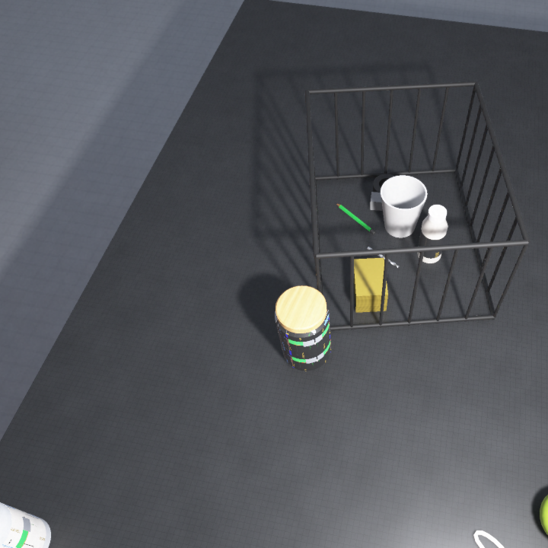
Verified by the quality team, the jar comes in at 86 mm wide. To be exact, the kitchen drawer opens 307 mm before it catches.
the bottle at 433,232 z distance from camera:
1071 mm
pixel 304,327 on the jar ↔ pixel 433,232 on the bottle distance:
347 mm
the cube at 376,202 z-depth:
1211 mm
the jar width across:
86 mm
